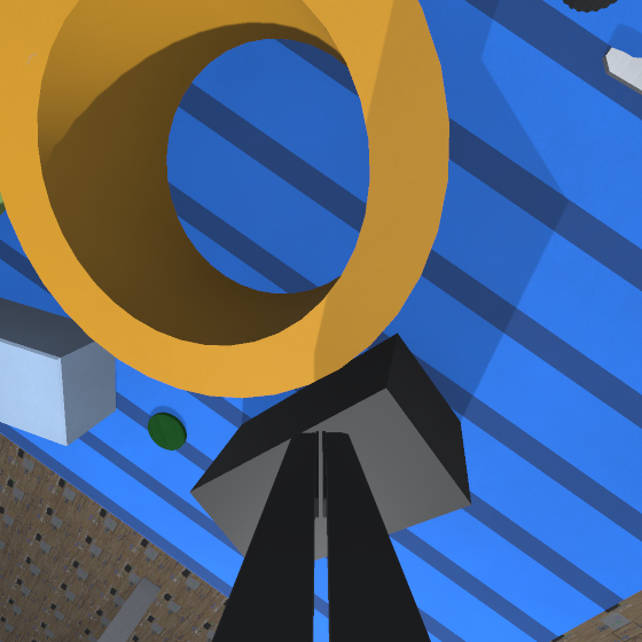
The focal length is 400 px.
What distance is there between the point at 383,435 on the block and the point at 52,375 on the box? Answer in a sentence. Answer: The 3D distance between the point at 383,435 on the block and the point at 52,375 on the box comes to 11.9 centimeters.
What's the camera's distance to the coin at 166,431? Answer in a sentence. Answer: The distance between the lens and the coin at 166,431 is 17.1 centimeters.
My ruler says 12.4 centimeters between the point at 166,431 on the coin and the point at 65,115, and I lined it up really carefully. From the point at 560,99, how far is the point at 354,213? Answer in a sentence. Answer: Measured in 3D, the distance from the point at 560,99 to the point at 354,213 is 6 centimeters.
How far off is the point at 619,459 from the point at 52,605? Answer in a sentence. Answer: Taking depth into account, the point at 52,605 and the point at 619,459 are 232.4 centimeters apart.
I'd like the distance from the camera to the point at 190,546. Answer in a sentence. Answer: Relative to the camera, the point at 190,546 sits at a depth of 19.5 centimeters.
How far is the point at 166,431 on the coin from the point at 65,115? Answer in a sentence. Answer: Taking depth into account, the point at 166,431 on the coin and the point at 65,115 are 12.4 centimeters apart.
